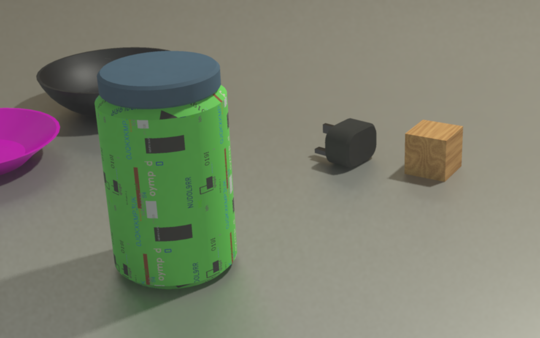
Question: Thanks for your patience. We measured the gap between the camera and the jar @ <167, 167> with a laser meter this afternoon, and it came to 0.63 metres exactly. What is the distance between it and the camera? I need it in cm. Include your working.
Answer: Distance from the camera ~ 63.0 cm (given)
Answer: 63.0 cm
